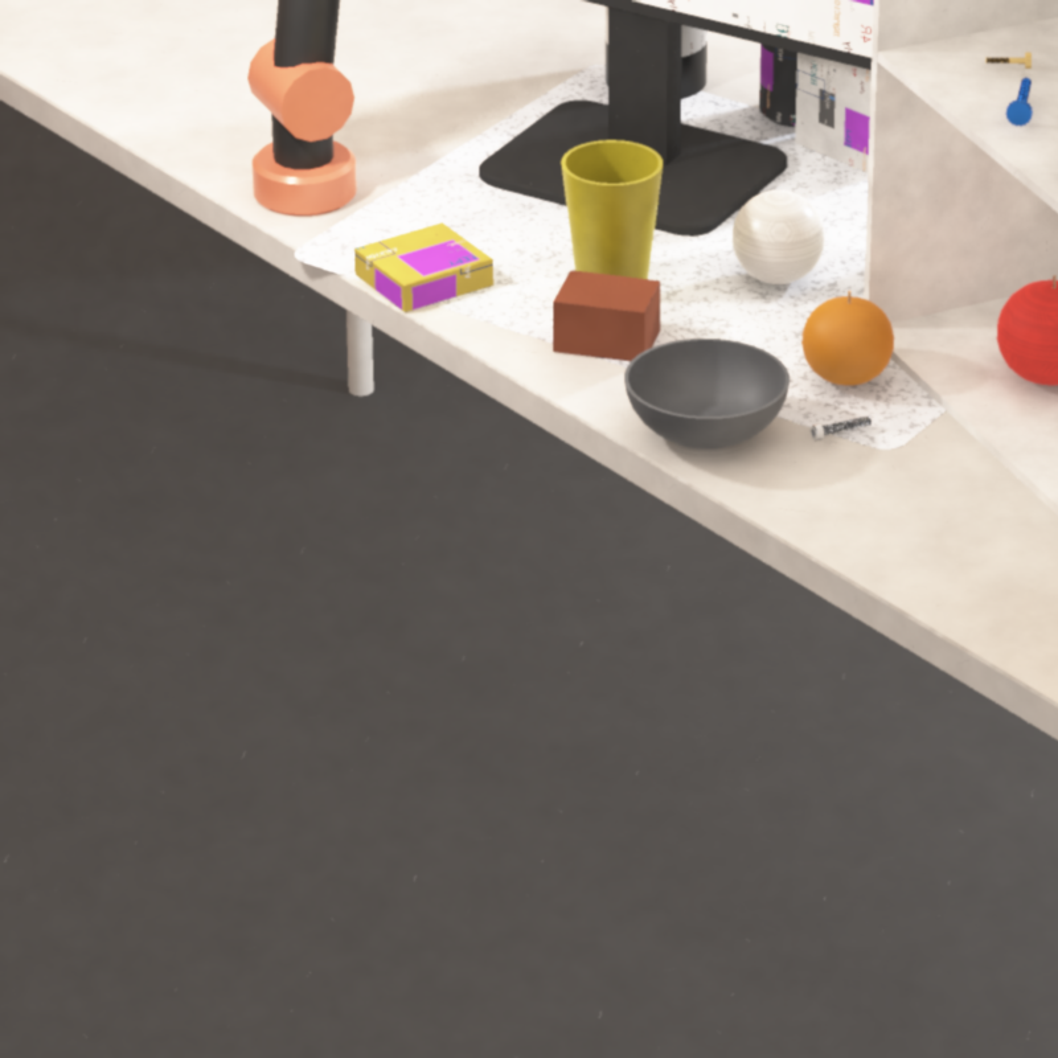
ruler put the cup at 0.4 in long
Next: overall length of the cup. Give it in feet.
Roughly 0.4 ft. The 0.4 in figure must have the wrong number or unit.
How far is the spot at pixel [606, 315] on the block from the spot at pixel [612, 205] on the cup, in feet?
Approx. 0.3 ft
